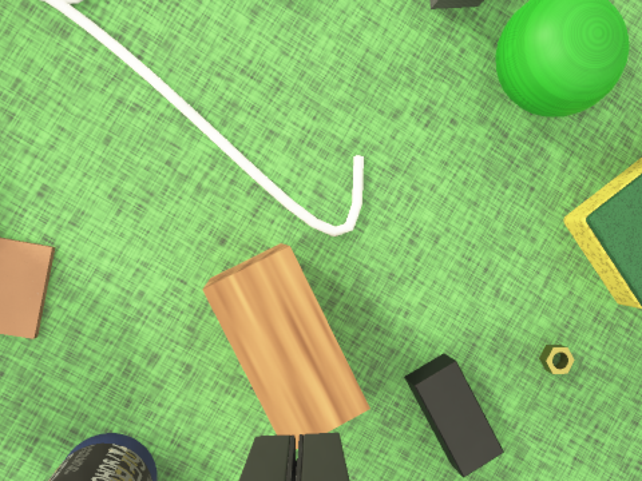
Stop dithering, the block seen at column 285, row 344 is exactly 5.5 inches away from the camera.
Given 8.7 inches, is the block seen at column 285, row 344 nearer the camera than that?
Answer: yep
